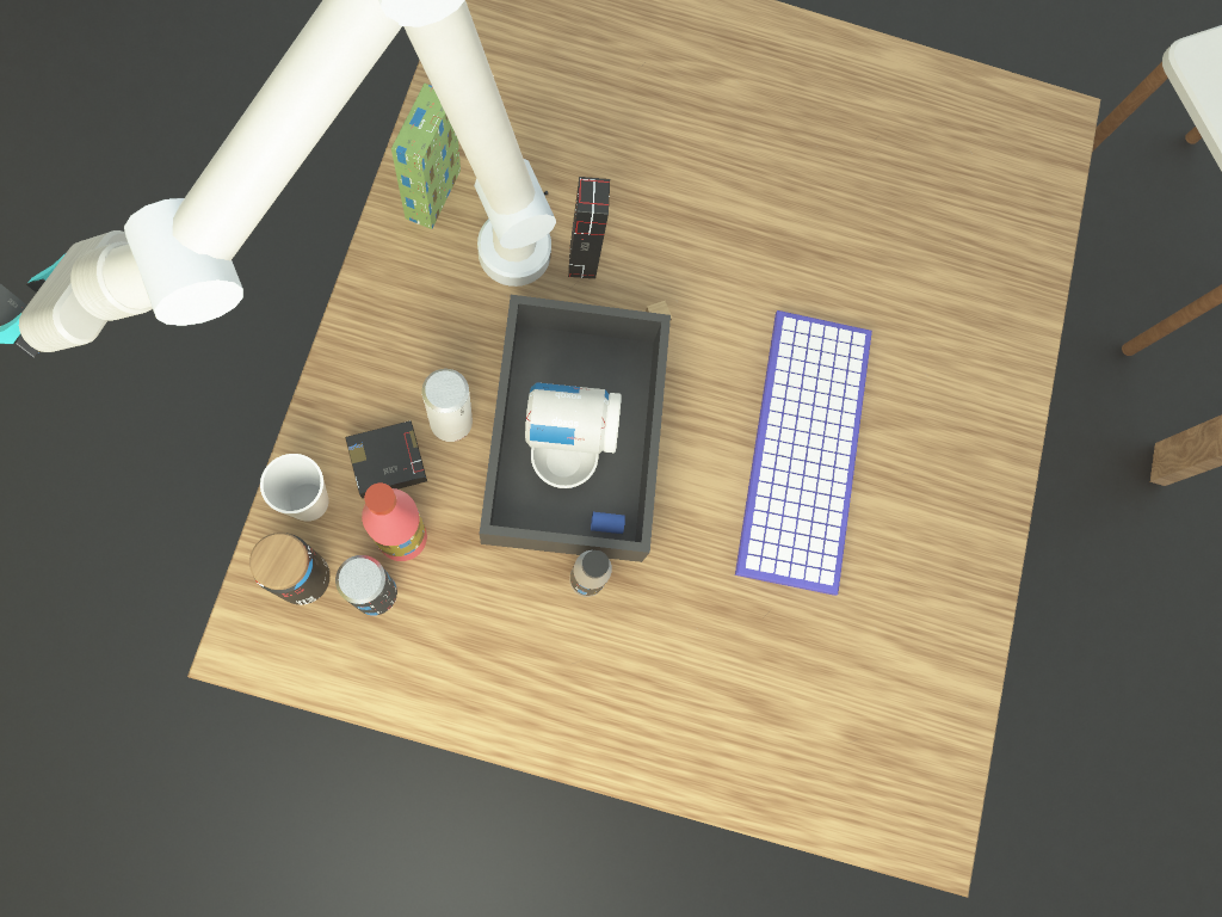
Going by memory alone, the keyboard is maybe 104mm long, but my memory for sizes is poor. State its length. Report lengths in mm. 353
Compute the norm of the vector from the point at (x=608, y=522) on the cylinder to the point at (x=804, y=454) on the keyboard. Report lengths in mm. 271
